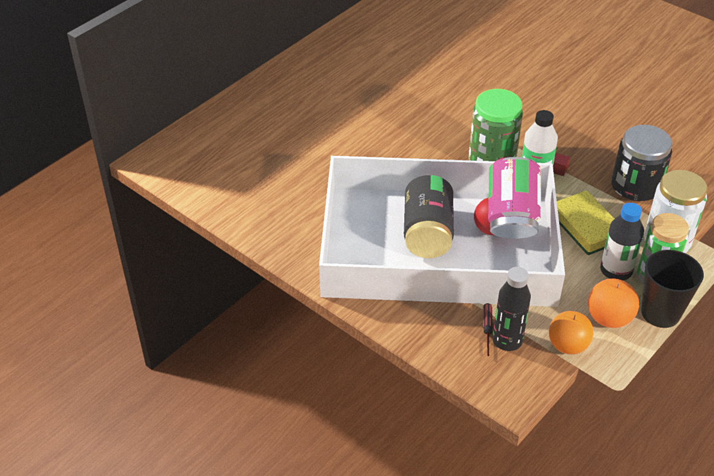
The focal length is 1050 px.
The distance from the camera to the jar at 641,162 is 1.8 m.
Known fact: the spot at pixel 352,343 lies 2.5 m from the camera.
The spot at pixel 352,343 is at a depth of 2.5 m.
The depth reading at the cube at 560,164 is 2 m.
